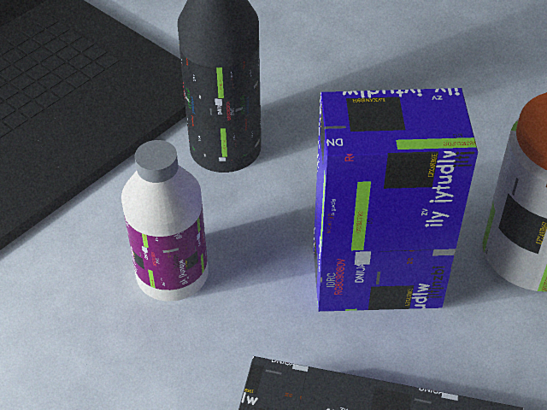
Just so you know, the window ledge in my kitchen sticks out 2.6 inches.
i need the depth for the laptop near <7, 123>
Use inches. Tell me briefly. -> Somewhere near 33.8 inches.
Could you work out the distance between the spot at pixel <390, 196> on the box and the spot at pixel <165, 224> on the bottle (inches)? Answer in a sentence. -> My estimate is 6.4 inches.
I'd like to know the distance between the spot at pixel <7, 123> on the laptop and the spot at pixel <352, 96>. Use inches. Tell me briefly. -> Straight line: 14.7 inches.
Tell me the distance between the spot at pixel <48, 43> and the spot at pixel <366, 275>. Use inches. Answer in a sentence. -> My estimate is 17.3 inches.
